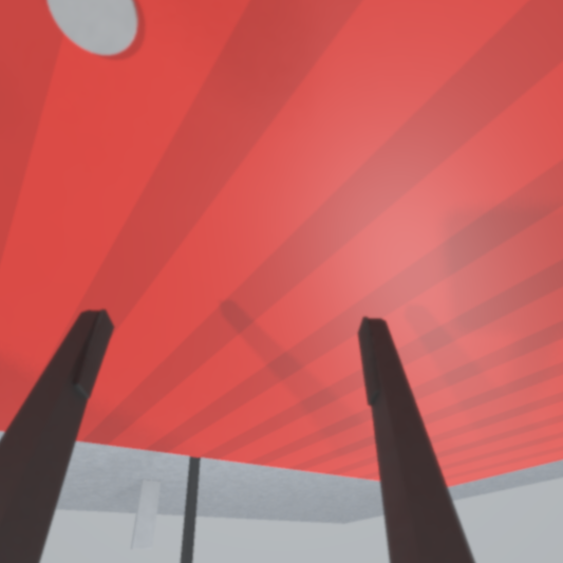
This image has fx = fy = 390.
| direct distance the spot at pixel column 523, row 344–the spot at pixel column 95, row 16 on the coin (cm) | 24.5 |
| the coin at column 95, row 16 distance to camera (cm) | 8.7 |
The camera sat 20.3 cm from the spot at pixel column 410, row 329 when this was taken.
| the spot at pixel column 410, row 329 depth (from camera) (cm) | 20.3 |
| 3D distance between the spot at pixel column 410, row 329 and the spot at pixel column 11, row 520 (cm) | 17.7 |
